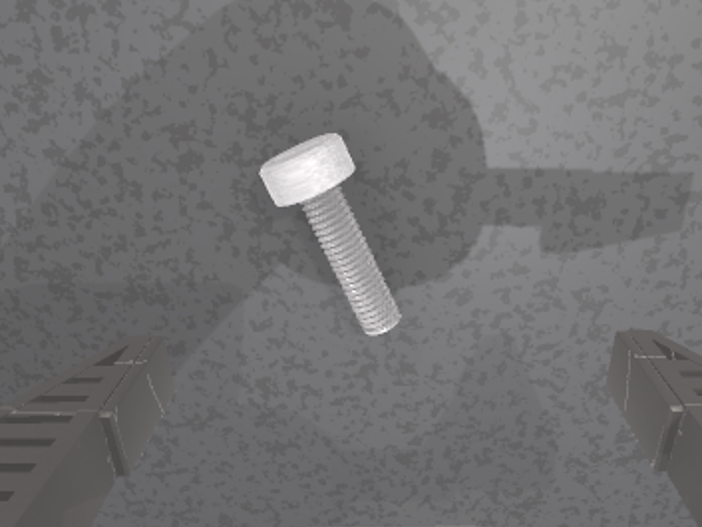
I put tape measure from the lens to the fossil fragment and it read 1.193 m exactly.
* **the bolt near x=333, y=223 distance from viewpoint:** 0.139 m
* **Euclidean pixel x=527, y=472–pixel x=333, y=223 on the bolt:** 0.119 m
